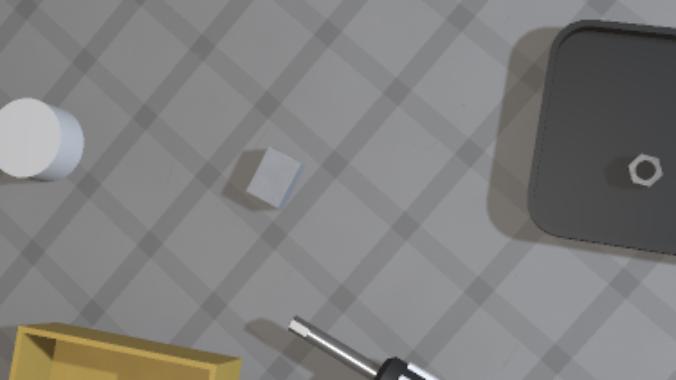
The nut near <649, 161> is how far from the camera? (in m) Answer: about 0.398 m
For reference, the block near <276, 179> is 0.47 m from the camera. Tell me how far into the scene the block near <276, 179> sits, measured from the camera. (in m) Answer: 0.47 m
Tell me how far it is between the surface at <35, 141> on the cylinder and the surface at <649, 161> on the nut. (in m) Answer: about 0.311 m
